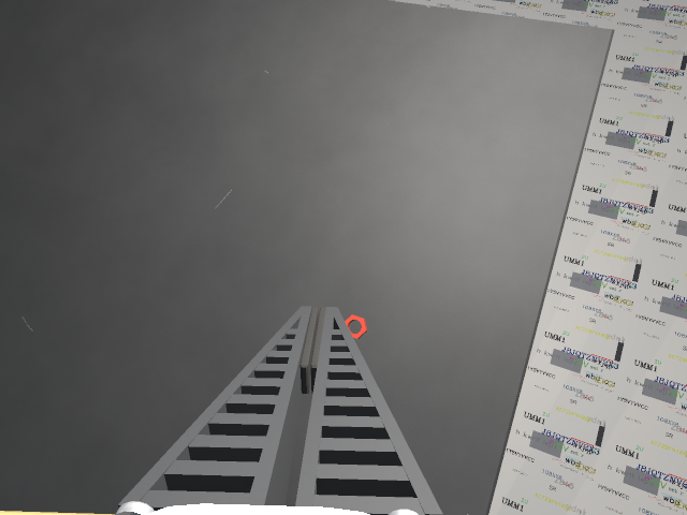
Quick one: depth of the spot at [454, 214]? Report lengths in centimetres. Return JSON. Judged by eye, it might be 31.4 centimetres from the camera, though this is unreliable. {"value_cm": 24}
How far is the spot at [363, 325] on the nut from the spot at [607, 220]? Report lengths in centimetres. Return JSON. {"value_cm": 82.7}
